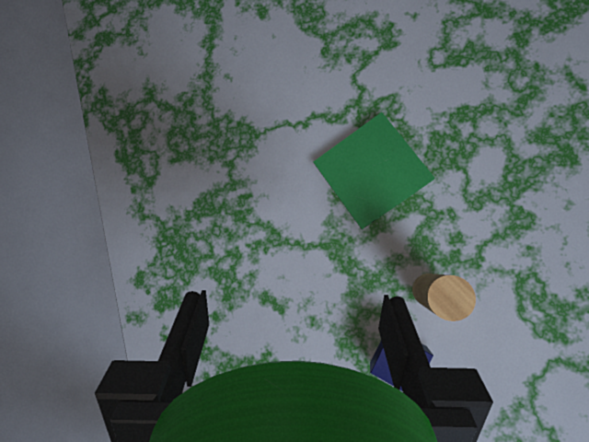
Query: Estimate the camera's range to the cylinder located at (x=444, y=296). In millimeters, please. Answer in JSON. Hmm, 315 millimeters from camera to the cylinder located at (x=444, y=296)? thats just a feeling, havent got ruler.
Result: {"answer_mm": 182}
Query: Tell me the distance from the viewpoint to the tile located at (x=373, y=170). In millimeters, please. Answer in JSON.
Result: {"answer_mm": 259}
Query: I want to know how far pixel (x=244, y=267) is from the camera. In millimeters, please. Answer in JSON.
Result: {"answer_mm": 275}
